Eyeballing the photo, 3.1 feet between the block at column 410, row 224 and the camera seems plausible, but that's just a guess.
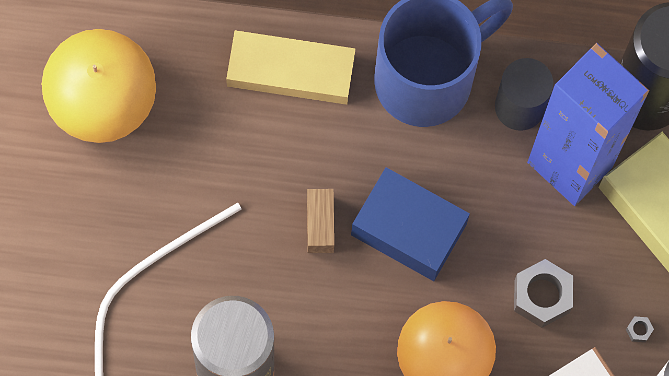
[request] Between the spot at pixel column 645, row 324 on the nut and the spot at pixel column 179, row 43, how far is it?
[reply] About 1.3 feet
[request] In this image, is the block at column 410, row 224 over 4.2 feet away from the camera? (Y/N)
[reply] Y
